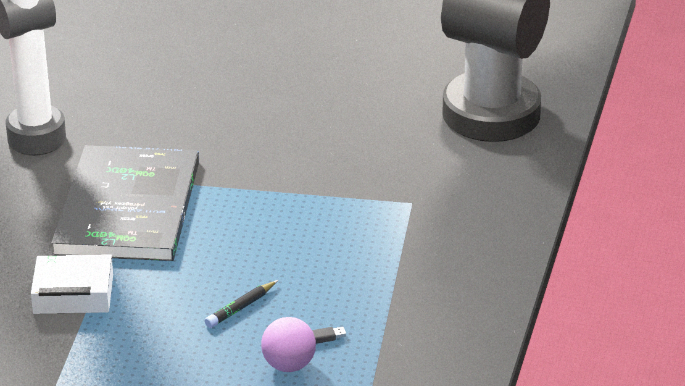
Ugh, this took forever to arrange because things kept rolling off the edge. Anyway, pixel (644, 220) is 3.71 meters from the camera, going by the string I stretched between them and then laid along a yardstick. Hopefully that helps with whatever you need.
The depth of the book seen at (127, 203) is 2.41 meters.
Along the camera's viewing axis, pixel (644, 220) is 3.71 meters out.
